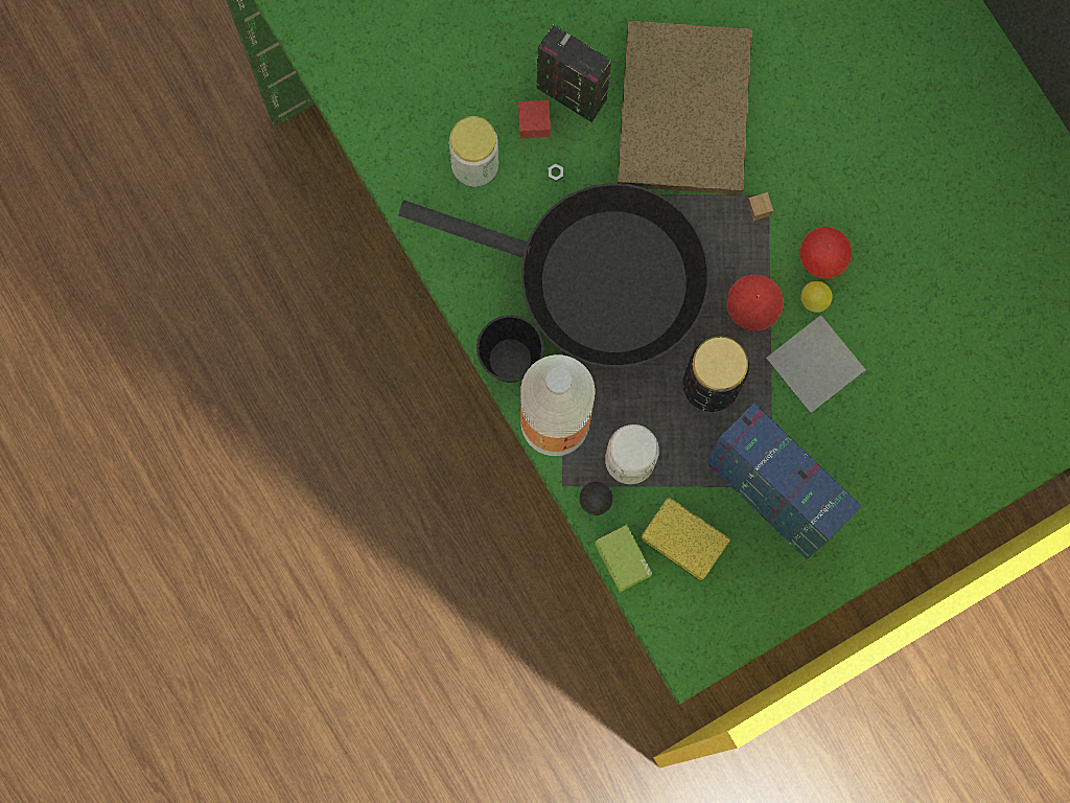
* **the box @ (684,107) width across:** 0.16 meters
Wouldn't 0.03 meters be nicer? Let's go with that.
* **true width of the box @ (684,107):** 0.16 meters
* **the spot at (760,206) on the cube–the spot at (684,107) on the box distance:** 0.16 meters
